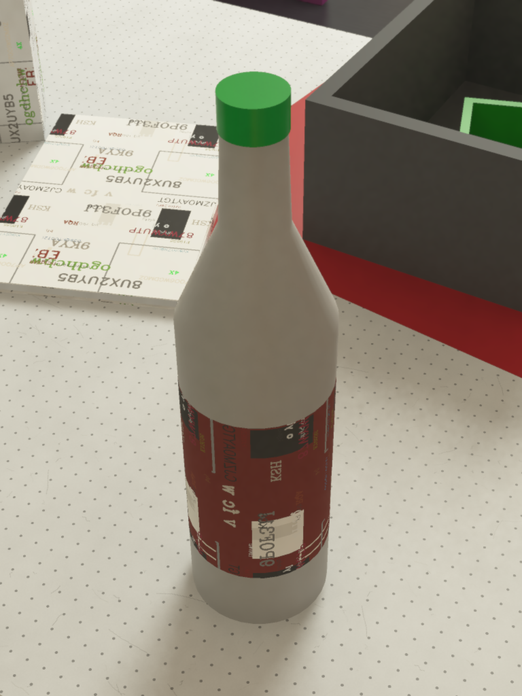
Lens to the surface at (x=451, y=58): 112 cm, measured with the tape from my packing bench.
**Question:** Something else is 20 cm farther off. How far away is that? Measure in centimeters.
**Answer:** 132 cm

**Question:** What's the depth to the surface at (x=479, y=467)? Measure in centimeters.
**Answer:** about 78.6 cm

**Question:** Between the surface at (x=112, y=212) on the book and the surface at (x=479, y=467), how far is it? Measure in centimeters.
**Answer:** about 40 cm

